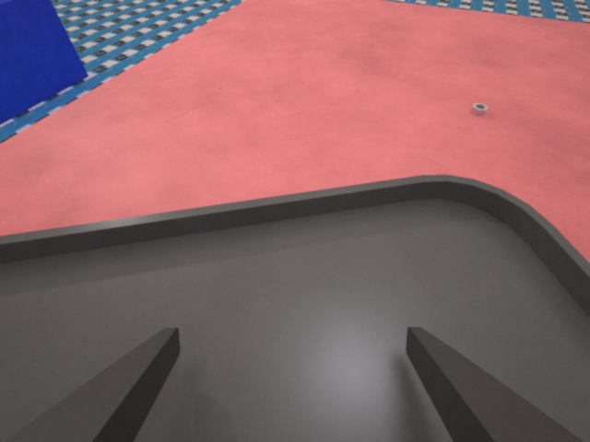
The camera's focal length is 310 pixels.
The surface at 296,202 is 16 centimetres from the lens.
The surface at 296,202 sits 16 centimetres from the camera.
